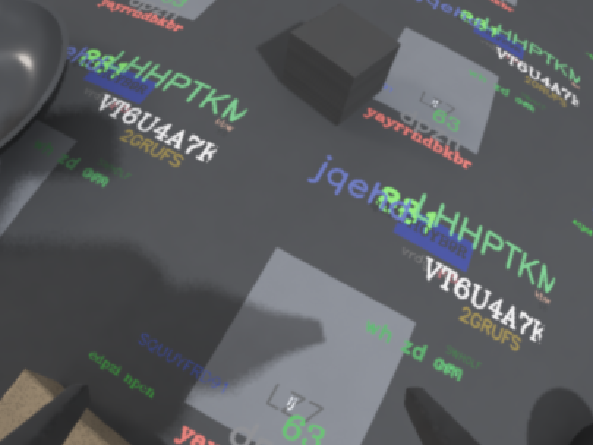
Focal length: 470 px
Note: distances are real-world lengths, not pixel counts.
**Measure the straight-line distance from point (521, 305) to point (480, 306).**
2.3 cm

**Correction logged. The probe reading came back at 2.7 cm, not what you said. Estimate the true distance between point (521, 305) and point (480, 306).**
2.7 cm

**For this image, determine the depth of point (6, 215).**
20.7 cm

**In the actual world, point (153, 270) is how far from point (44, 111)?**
12.2 cm

